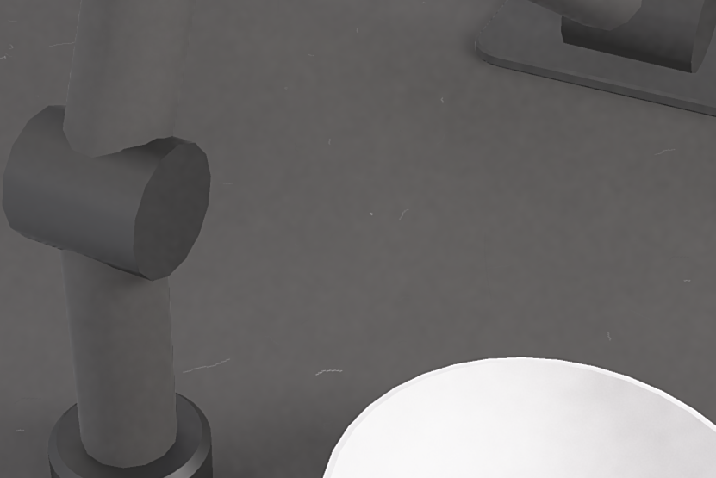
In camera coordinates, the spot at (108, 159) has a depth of 19.5 inches.
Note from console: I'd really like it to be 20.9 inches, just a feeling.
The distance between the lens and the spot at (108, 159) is 19.5 inches.
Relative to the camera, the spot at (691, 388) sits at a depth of 27 inches.
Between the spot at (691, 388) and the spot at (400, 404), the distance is 6.9 inches.
